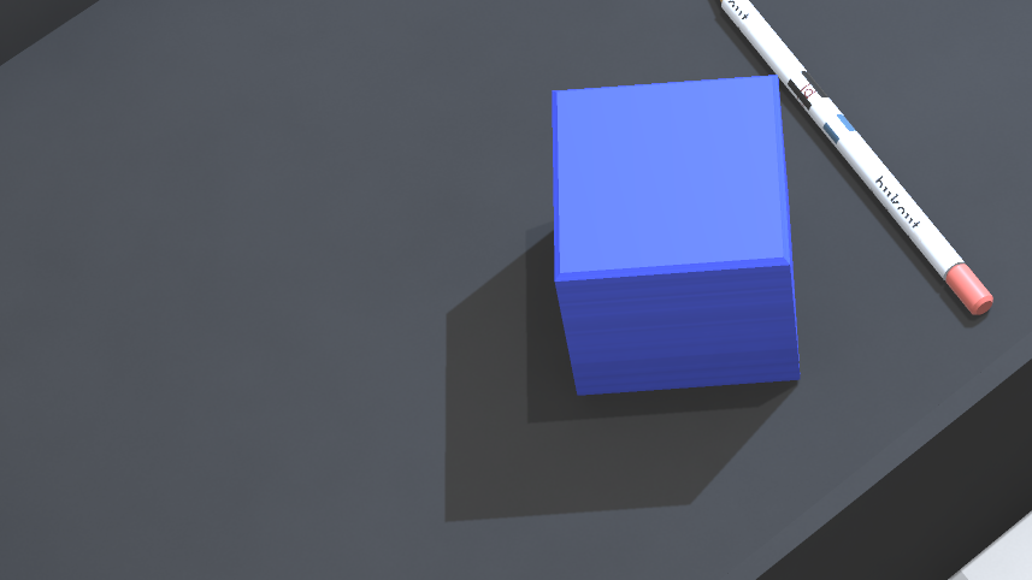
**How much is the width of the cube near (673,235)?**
I'd put it at 2.3 inches.

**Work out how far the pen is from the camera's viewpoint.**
Maybe 34.6 inches.

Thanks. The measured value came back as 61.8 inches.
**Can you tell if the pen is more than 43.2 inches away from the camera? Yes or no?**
yes

